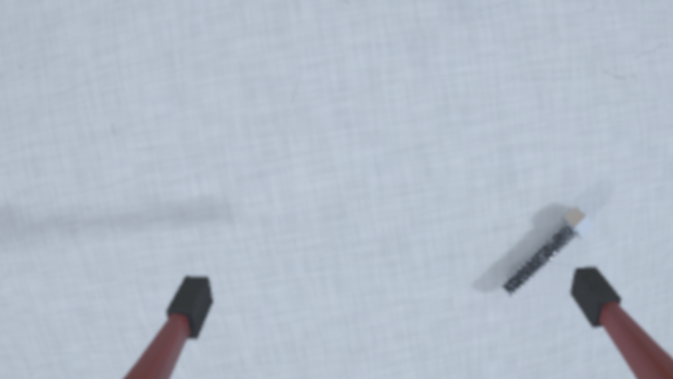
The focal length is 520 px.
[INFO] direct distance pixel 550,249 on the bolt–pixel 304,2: 5.6 in
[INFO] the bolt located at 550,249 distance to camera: 8 in
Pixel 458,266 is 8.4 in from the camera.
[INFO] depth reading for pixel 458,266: 8.4 in
